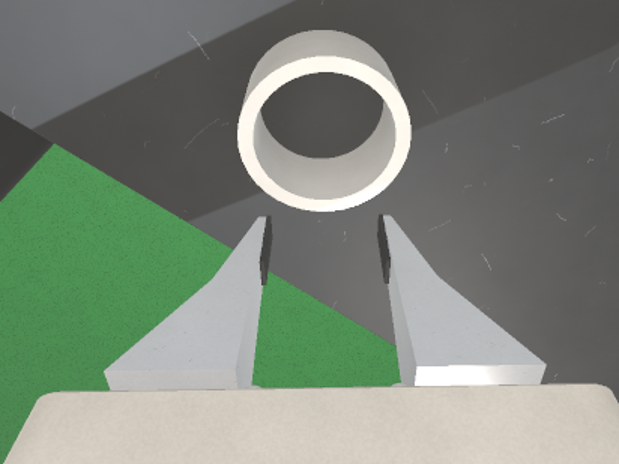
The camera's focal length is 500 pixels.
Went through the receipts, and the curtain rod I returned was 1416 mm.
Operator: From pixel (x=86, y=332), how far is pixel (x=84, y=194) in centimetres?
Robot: 50.3 cm
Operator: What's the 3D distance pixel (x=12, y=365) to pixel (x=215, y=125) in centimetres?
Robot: 166.5 cm
